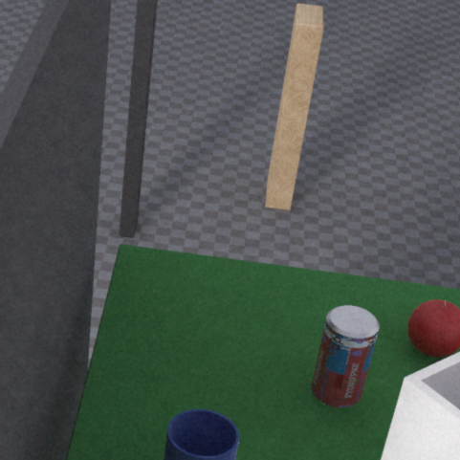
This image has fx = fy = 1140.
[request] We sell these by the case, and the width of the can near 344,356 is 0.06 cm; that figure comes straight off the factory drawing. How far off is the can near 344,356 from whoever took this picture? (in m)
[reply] Approximately 1.41 m.
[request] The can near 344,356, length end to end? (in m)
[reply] Probably 0.13 m.
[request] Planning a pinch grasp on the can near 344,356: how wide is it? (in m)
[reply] I think there's been a mix-up: it looks like 0.06 m, not 0.06 cm.
